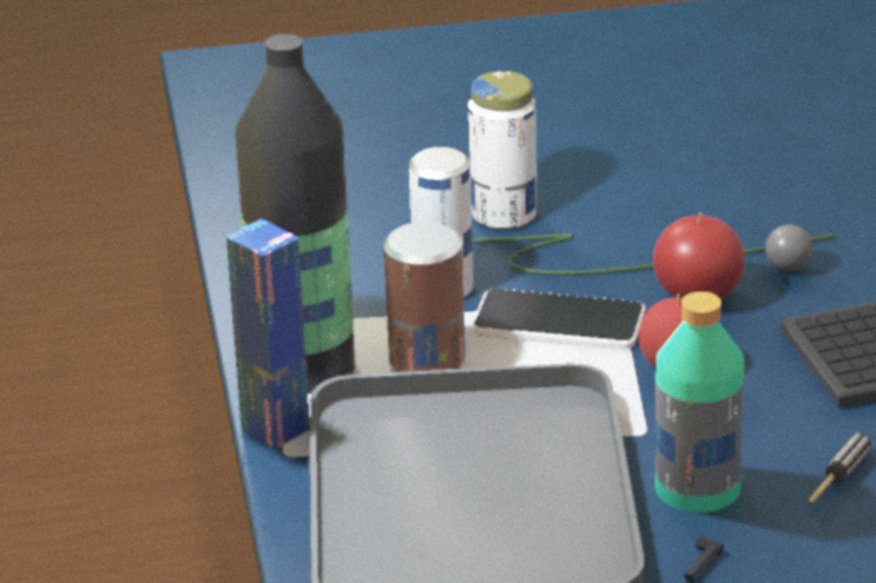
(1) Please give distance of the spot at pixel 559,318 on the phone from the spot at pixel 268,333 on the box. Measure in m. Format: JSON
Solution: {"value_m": 0.32}
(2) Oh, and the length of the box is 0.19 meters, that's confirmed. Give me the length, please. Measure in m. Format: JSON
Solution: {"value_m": 0.19}
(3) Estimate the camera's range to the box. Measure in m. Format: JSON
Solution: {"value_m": 2.25}
